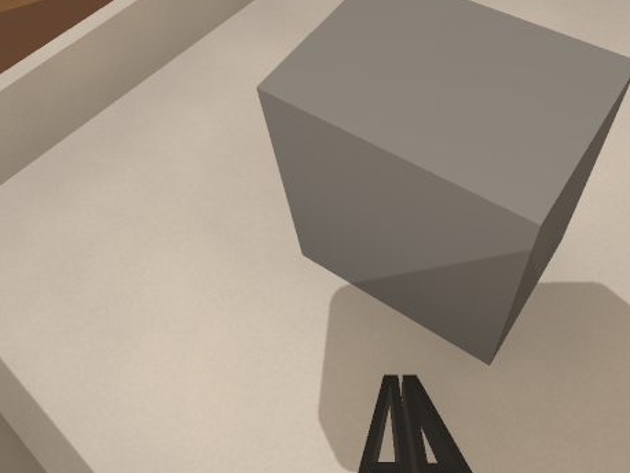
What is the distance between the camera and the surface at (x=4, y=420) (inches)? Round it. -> 5 inches
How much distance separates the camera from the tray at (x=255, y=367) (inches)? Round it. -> 5 inches
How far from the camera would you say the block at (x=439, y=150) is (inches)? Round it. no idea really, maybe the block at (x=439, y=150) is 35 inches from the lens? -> 3 inches
